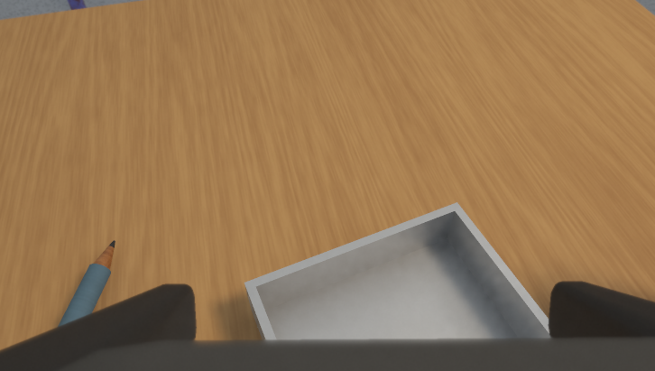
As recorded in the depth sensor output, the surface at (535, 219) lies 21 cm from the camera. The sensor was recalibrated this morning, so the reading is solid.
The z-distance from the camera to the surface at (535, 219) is 21 cm.
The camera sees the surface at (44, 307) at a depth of 18.6 cm.
